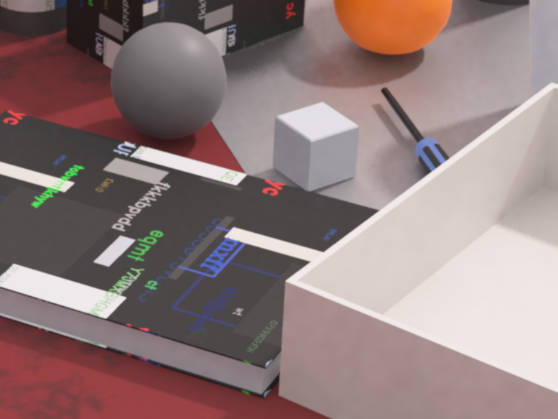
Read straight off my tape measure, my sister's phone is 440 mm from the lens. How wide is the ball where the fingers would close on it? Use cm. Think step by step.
Depth: about 117.3 cm
Opposite edges: (127, 40), (209, 122)
Apparent span = sqrt((209 - 127)^2 + (122 - 40)^2) = 116 px
Focal length: about 2320 px
Physical span = depth * apparent span / focal length = 117.3 * 116 / 2320 = 5.9 cm
